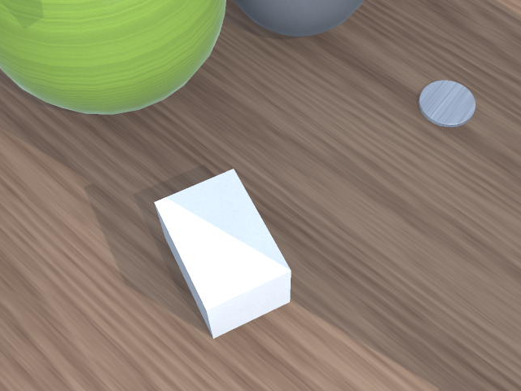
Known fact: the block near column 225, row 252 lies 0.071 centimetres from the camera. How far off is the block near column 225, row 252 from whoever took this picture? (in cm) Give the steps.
0.071 centimetres can't be right, so I'll go by the picture.
Actual span ≈ 4.4 cm
Opposite edges: (195, 185), (258, 317)
Span in the image = √((258 - 195)² + (317 - 185)²) = 146 px
Focal length ≈ 700 px
Depth = focal length · actual span / span in the image = 700 · 4.4 / 146 = 21.1 cm
